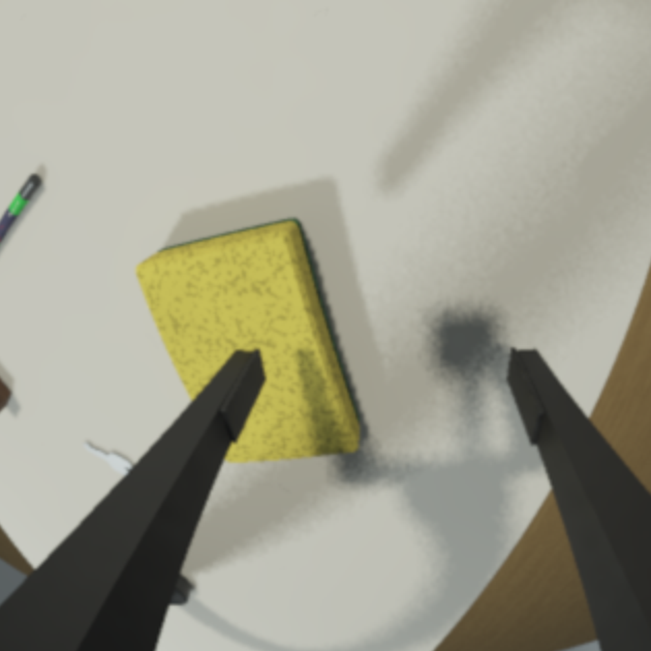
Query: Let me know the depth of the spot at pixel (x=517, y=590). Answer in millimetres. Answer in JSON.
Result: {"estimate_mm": 1975}
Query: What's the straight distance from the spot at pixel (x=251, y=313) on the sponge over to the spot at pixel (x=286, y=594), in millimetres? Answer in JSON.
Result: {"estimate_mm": 317}
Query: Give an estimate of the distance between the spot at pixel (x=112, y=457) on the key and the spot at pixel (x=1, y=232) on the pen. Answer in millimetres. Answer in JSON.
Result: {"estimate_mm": 163}
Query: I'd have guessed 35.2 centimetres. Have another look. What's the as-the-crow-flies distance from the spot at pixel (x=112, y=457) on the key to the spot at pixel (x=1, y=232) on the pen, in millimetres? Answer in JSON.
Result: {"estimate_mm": 163}
